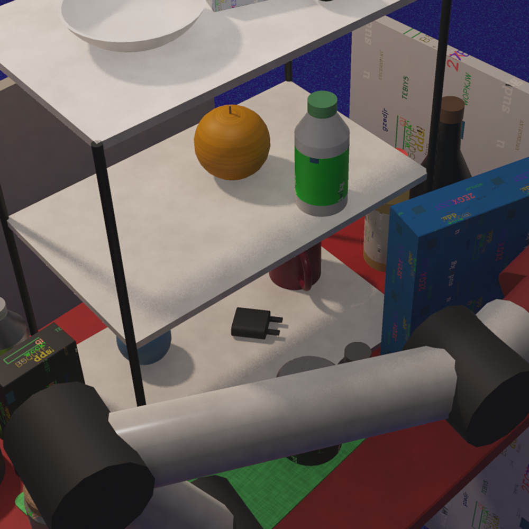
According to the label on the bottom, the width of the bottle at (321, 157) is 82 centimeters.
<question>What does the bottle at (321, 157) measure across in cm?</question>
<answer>82 centimeters can't be right. It looks like about 5.5 centimeters.</answer>
